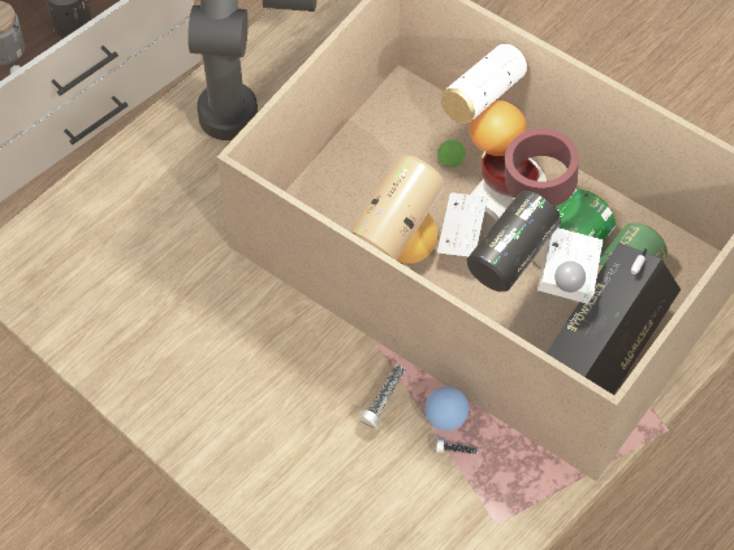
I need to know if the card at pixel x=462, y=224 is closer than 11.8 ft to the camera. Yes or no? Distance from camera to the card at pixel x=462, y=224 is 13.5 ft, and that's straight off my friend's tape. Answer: no
